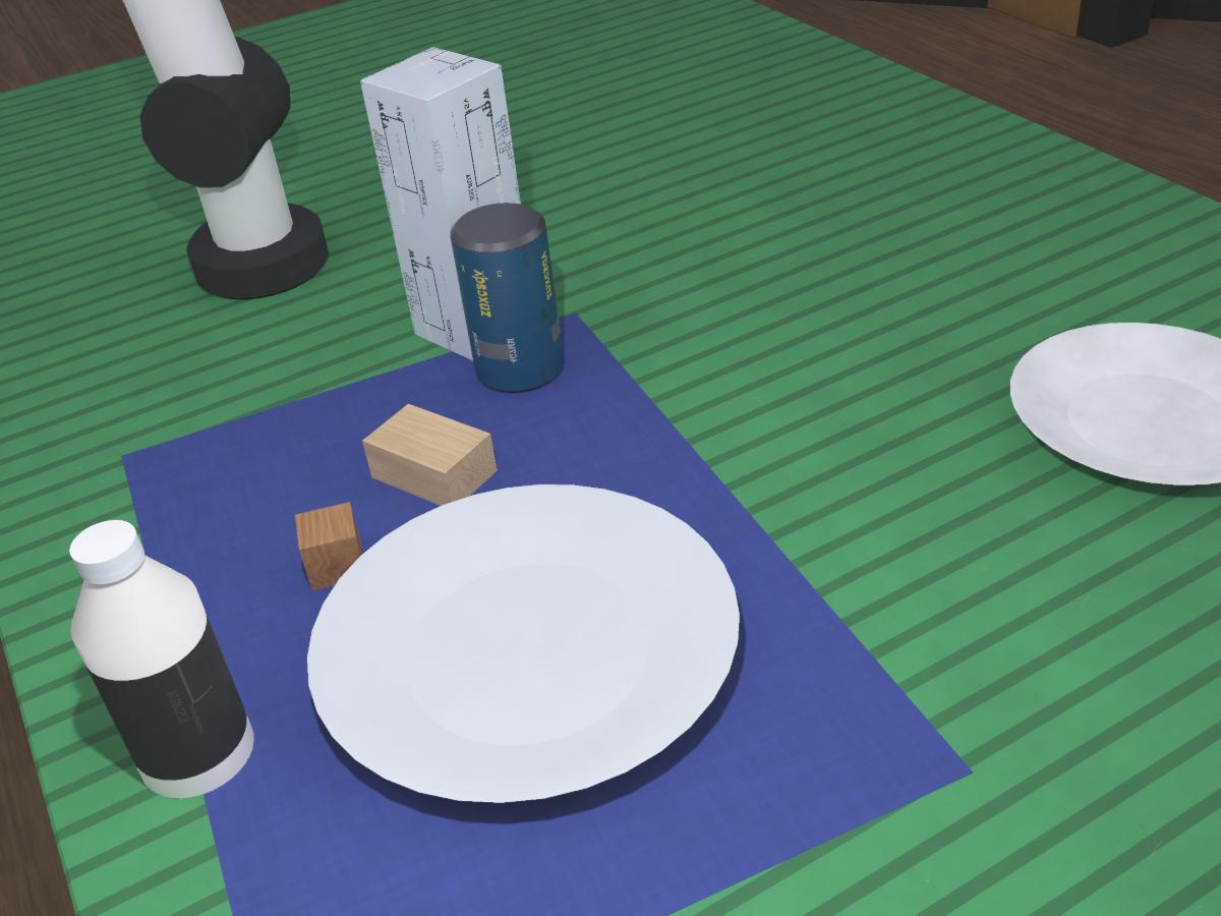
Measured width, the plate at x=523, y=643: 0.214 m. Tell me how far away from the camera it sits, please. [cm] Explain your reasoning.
Actual span: about 21.4 cm (as stated)
Endpoints: (312, 695), (733, 590)
Apparent span = sqrt((733 - 312)^2 + (695 - 590)^2) = 434 px
Focal length: about 1270 px
Distance = focal length * actual span / apparent span = 1270 * 21.4 / 434 = 62.6 cm
